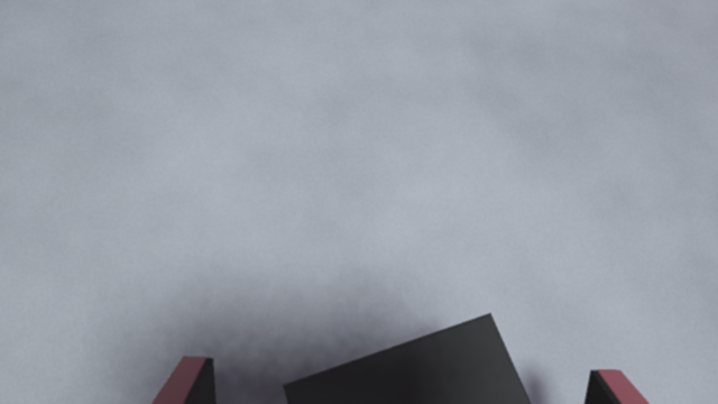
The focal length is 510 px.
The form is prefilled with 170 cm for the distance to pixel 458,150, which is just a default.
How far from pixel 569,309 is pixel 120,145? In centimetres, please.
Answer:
In the real scene, pixel 120,145 and pixel 569,309 are separated by 15 cm, point to point.
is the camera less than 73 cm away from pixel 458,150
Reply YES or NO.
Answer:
YES.
